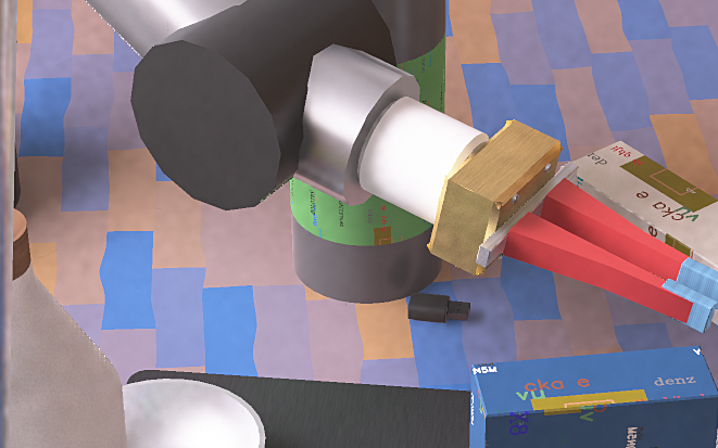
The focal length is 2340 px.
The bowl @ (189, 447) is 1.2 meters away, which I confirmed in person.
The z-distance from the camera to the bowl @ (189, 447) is 1.2 meters.
